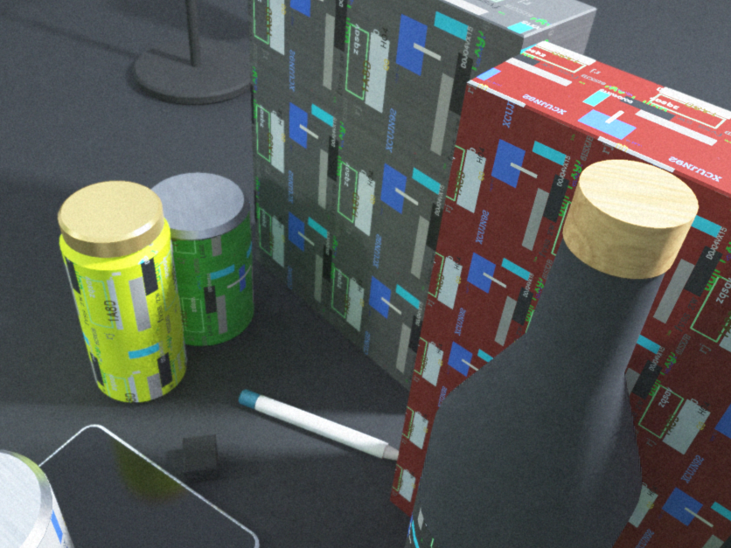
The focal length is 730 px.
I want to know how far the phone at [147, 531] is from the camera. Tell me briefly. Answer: Around 41.7 cm.
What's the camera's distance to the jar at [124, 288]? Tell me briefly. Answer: Looks like 41.9 cm.
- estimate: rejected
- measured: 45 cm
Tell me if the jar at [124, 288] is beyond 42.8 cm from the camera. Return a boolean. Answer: True
